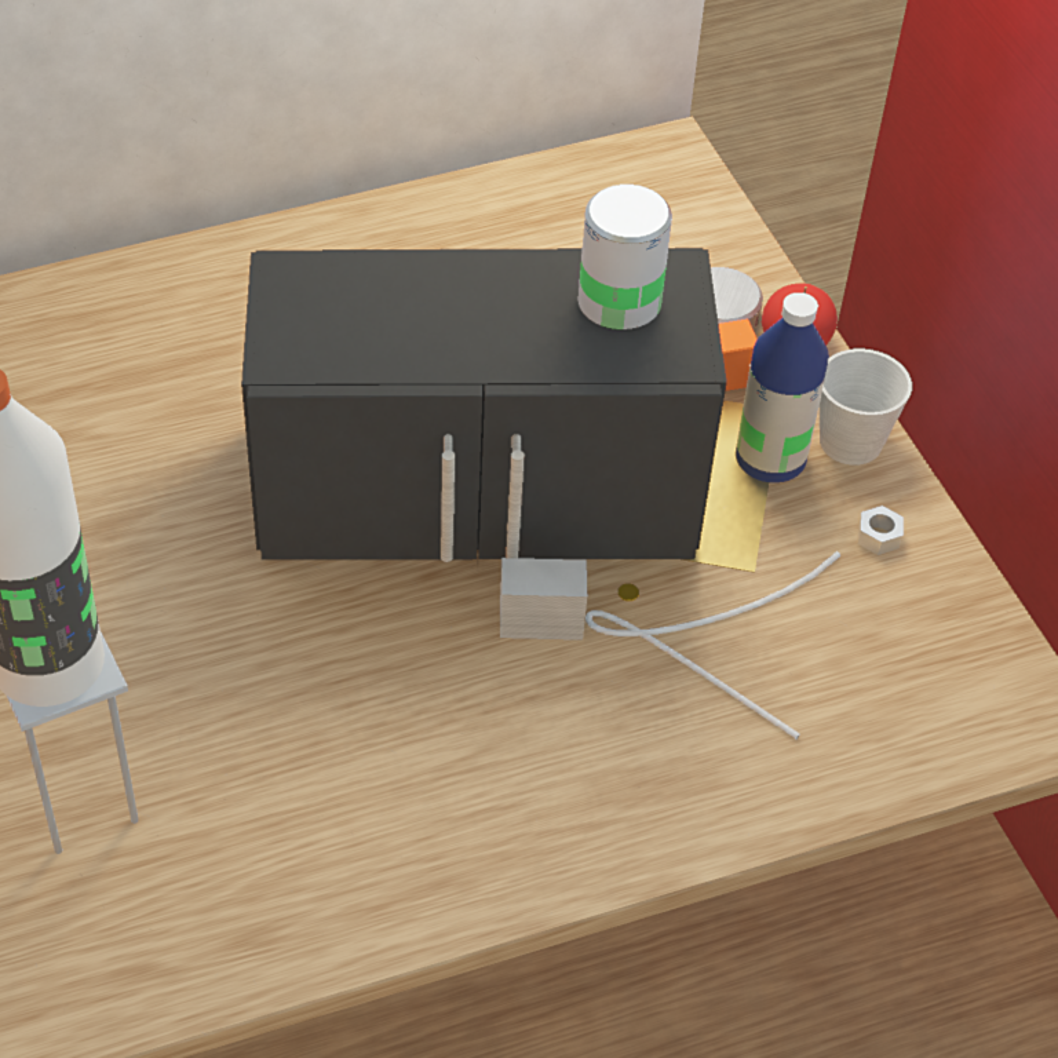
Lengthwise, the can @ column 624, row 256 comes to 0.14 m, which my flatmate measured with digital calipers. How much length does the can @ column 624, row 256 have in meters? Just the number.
0.14
